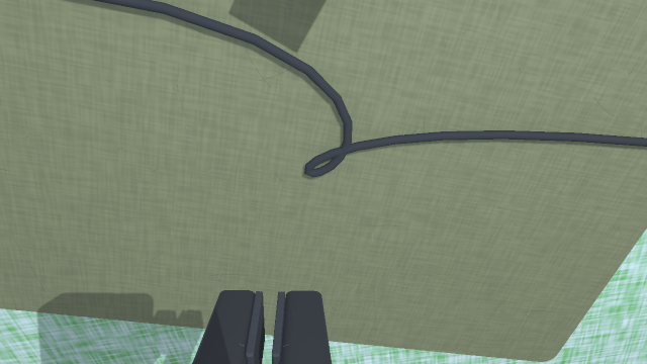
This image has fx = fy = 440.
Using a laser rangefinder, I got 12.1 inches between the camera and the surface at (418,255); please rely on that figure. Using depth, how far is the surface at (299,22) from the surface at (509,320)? Approx. 10.8 inches.
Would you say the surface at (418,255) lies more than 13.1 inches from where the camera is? No.
